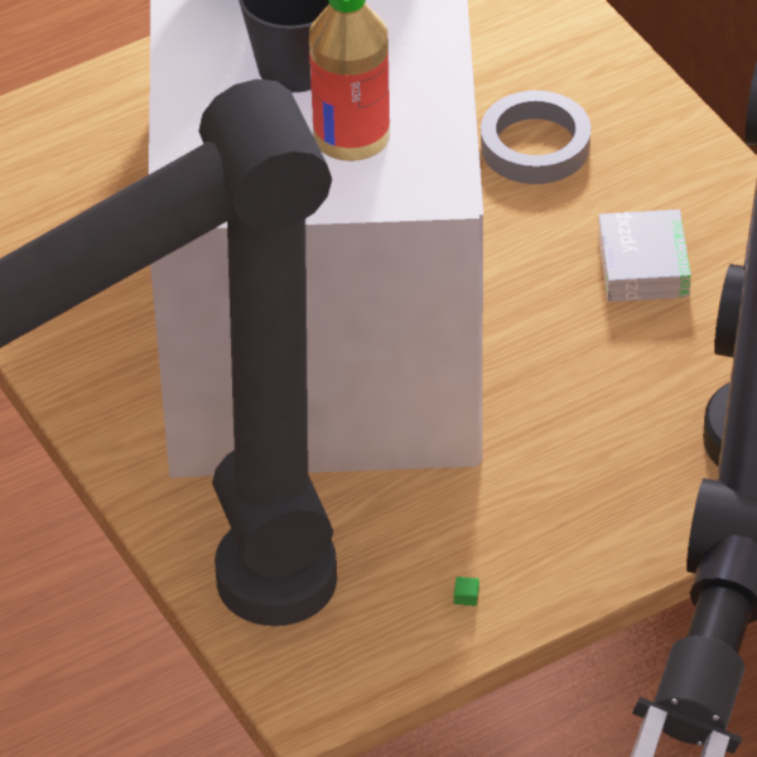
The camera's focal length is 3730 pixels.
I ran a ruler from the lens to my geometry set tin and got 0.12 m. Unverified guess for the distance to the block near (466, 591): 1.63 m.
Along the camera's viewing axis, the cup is 3.1 m out.
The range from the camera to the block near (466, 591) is 3.16 m.
